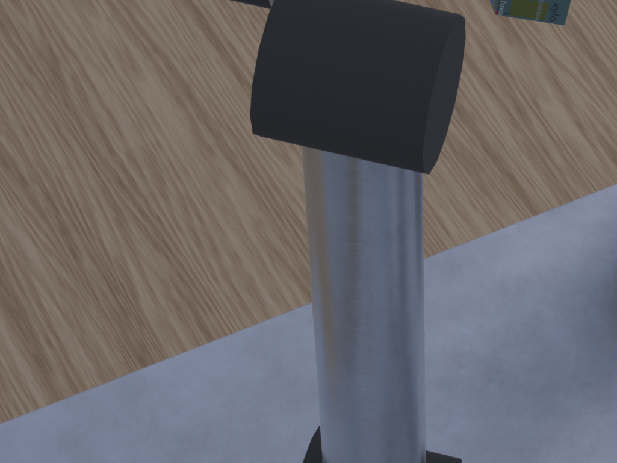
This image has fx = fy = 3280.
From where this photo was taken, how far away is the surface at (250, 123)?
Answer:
305cm
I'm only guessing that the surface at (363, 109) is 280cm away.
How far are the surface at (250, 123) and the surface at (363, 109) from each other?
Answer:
176cm
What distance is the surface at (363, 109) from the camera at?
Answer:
129cm
